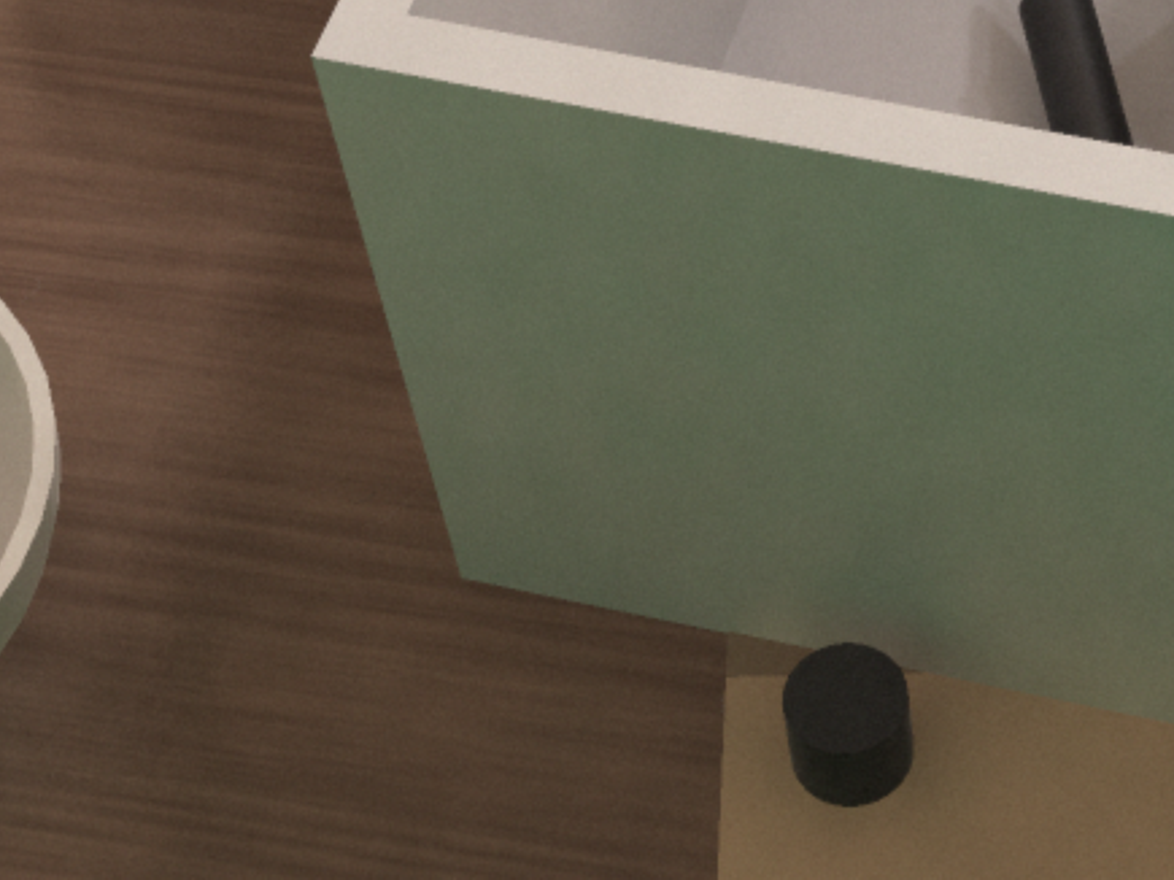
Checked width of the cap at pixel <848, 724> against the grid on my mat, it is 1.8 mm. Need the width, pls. It looks closer to 1.8 cm, so I'd double-check that 1.8 mm.
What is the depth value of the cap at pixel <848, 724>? About 49.1 cm from the camera.
